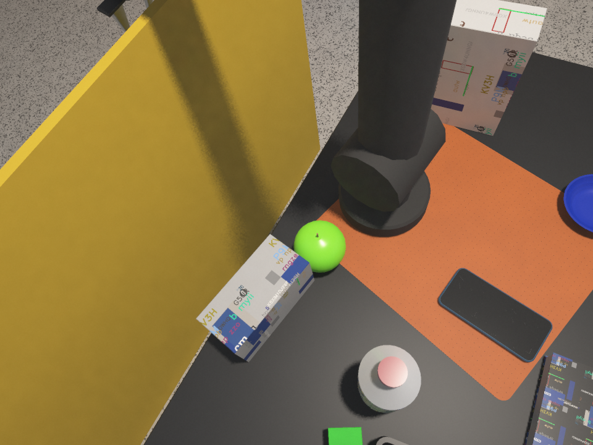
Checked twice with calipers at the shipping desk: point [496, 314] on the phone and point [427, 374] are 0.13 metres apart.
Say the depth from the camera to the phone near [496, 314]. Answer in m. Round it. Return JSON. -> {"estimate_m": 0.6}
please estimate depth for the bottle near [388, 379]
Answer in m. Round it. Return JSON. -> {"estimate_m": 0.44}
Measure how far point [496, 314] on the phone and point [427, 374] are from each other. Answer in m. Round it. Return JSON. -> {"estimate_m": 0.13}
